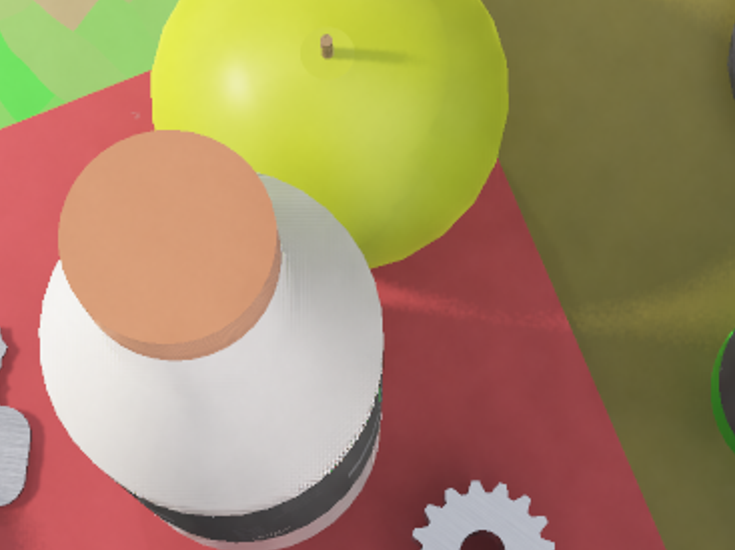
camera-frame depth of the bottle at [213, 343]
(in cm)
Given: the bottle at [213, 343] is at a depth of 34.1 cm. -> 34.1
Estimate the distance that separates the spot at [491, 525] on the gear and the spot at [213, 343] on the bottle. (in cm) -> 21.1
